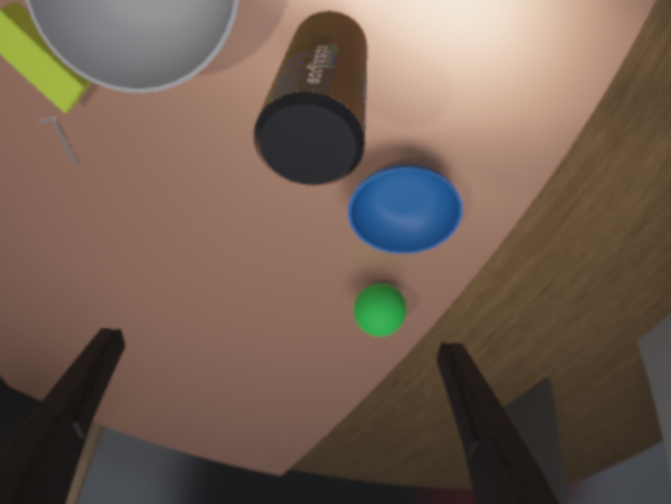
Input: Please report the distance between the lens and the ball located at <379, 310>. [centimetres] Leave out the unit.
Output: 44.1
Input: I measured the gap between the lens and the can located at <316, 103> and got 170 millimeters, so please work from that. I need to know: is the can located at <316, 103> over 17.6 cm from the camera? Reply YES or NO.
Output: NO
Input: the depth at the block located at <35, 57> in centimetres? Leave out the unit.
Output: 25.6
